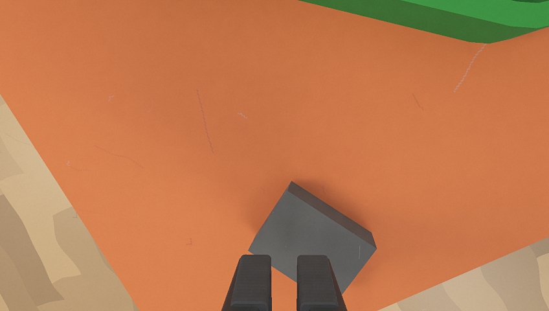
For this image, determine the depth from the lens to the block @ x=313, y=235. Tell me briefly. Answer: That's 154 mm.
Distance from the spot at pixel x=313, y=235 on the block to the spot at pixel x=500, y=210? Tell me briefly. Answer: I'd say 86 mm.
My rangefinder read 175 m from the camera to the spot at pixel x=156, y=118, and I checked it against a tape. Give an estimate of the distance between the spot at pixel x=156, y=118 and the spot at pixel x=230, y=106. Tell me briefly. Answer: Roughly 39 mm in a straight line.
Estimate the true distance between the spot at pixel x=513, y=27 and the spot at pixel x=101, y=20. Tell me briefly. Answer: They're about 175 mm apart.
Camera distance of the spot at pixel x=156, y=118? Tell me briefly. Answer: That 175 m doesn't fit this picture. I'd estimate 175 mm.
